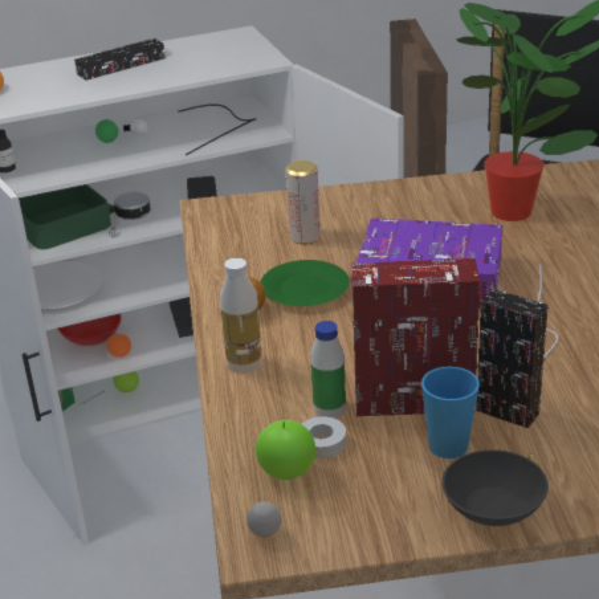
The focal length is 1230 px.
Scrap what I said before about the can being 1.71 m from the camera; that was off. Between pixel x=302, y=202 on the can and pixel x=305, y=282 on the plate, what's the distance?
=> 0.15 m
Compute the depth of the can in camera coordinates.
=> 2.04 m
